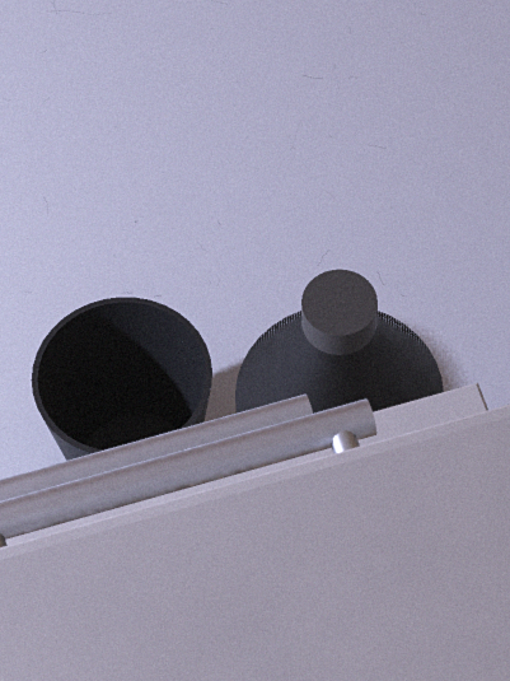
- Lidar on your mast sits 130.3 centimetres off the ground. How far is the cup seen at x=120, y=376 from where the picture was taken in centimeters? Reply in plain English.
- The cup seen at x=120, y=376 is at a depth of 130 centimetres.
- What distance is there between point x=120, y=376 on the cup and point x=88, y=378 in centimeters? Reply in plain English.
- A straight line from point x=120, y=376 on the cup to point x=88, y=378 would be 1.9 centimetres long.
